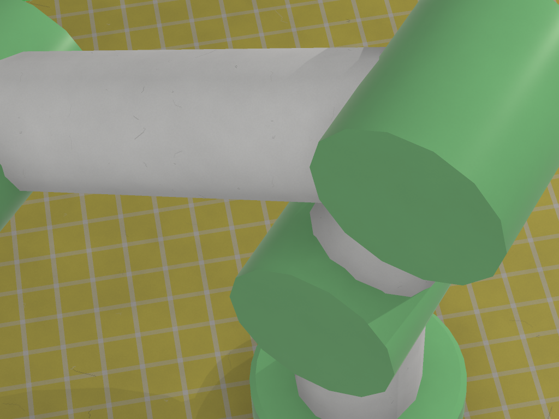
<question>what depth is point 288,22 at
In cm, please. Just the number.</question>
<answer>133.1</answer>
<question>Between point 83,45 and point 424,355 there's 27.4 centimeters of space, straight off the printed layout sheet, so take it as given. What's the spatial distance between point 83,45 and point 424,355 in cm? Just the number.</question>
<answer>27.4</answer>
